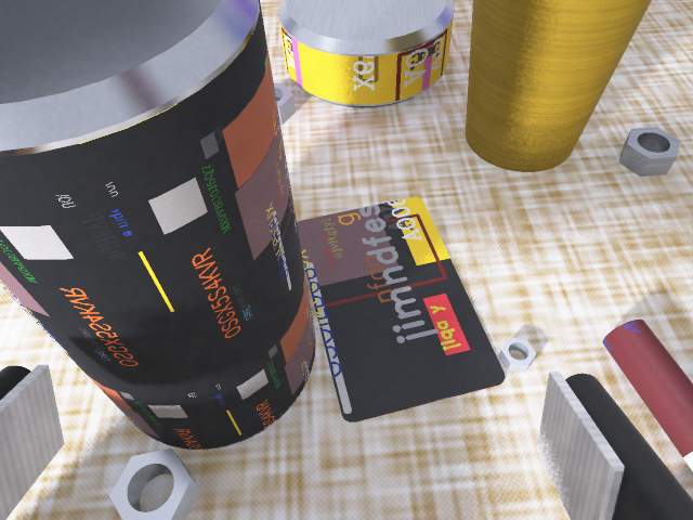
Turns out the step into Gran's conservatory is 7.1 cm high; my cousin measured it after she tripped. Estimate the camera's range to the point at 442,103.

About 26 cm

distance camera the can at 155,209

About 8.2 cm

